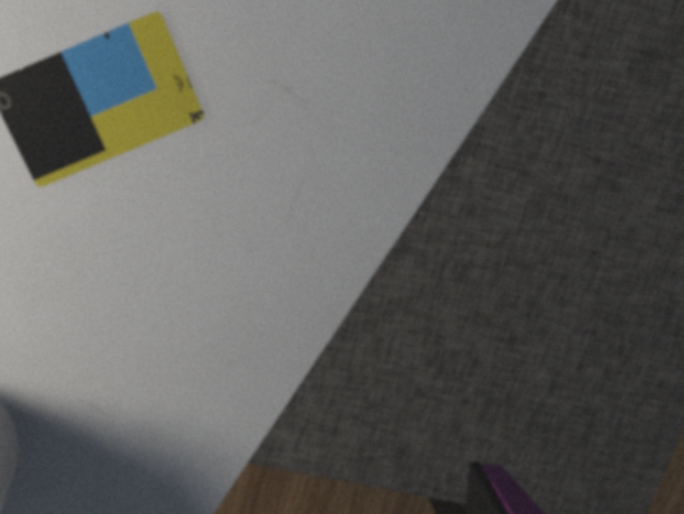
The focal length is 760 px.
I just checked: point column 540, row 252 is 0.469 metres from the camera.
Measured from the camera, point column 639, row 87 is 0.445 metres away.
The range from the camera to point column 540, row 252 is 0.469 metres.
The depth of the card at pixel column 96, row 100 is 0.383 metres.
